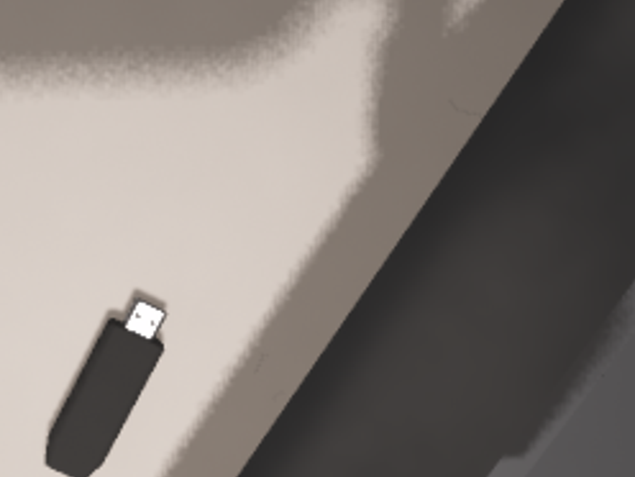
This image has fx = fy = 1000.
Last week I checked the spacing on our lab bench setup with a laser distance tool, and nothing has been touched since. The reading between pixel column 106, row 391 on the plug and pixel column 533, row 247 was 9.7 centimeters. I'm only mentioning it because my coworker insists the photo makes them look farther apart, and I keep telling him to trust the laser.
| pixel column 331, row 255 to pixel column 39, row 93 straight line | 7.4 centimeters. |
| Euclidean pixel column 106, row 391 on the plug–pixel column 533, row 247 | 9.7 centimeters. |
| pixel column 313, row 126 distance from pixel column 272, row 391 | 6.1 centimeters. |
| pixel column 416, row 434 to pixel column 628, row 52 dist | 7.6 centimeters. |
